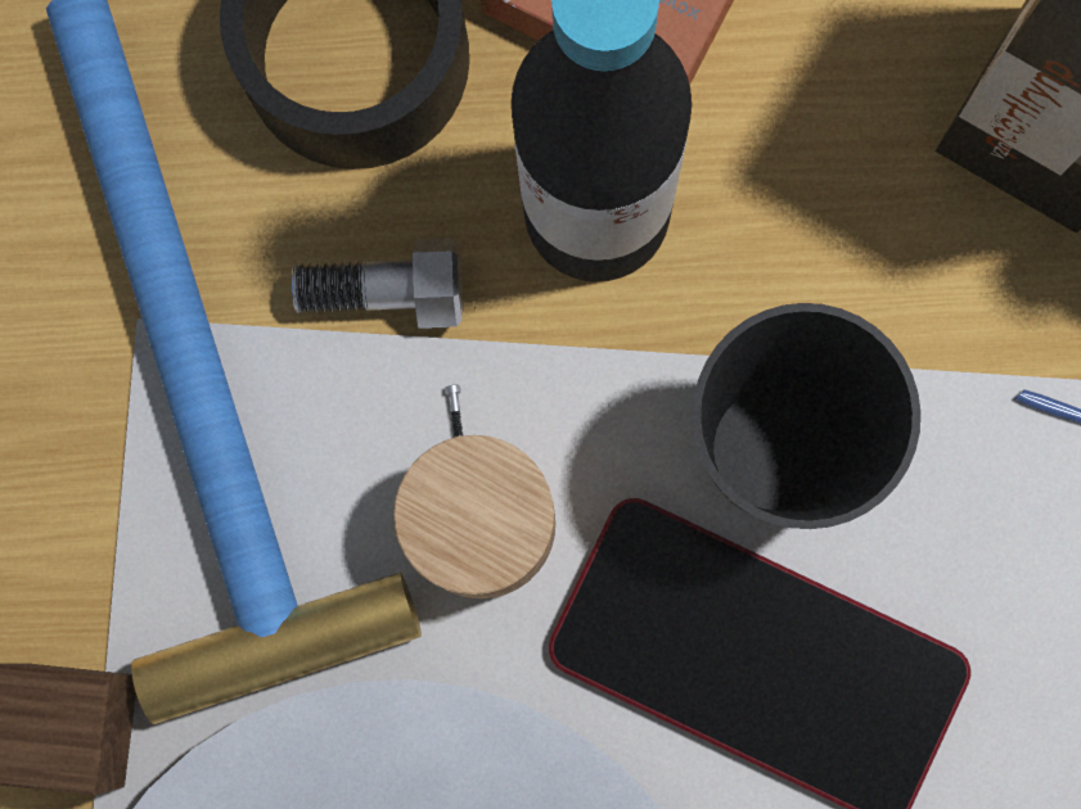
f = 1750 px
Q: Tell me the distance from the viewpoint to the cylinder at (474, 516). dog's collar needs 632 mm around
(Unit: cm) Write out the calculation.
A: Actual size ≈ 6.0 cm
Endpoints: (393, 516), (554, 516)
Size in pixels = 554 − 393 = 161 px
Depth = focal length × actual size / size in pixels = 1750 × 6.0 / 161 = 65.2 cm
